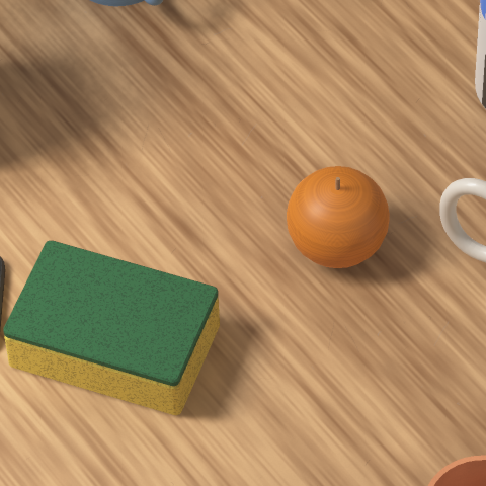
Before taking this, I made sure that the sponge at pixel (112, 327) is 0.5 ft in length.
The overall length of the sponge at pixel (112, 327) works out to 0.5 ft.
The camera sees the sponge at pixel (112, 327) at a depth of 7.5 ft.
